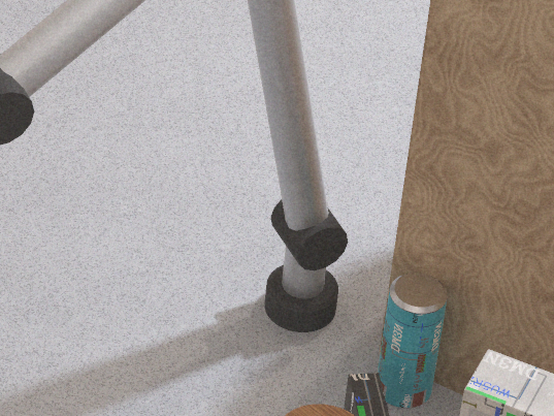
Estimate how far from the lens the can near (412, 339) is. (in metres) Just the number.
2.45
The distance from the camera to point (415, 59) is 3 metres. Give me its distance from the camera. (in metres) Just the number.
3
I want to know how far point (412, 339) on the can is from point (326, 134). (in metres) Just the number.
0.42
